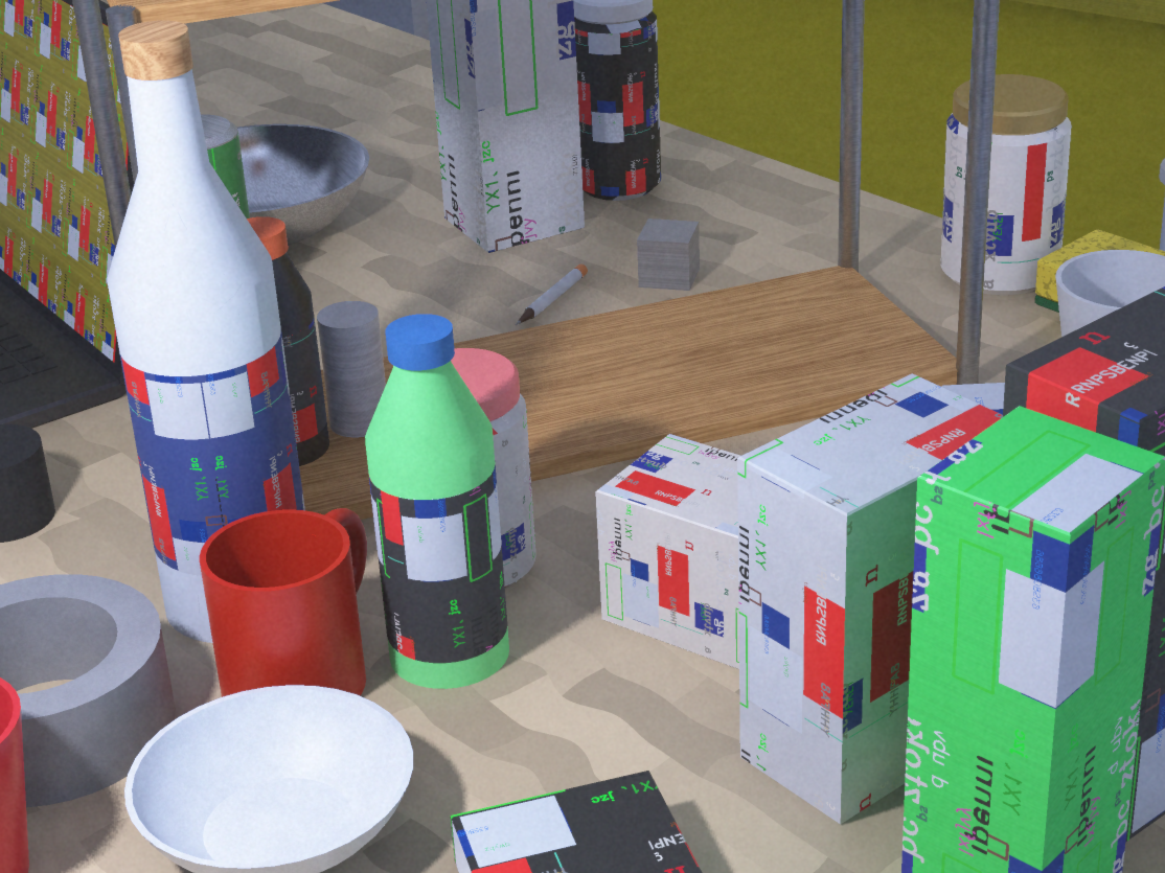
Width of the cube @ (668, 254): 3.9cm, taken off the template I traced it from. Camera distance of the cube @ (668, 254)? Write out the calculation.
Actual size = 3.9 cm (given)
Opposite edges: (638, 254), (699, 254)
Apparent size = 699 - 638 = 61 px
Focal length ≈ 2090 px
Depth = focal length · actual size / apparent size = 2090 · 3.9 / 61 = 133.6 cm
